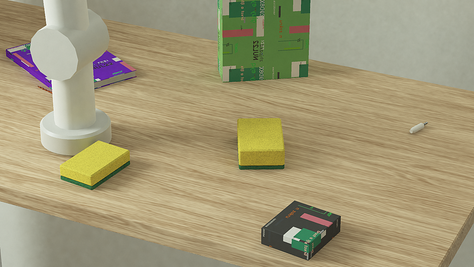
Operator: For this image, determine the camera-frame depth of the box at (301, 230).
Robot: Around 1.65 m.
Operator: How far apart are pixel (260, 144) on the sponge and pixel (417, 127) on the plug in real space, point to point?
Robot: That's roughly 0.27 m.
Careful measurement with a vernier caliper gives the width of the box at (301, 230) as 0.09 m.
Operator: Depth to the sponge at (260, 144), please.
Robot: That's 1.98 m.
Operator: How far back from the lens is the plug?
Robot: 2.09 m.
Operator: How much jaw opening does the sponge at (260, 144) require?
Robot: 0.07 m wide.
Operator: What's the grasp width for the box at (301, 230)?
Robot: The answer is 0.09 m.
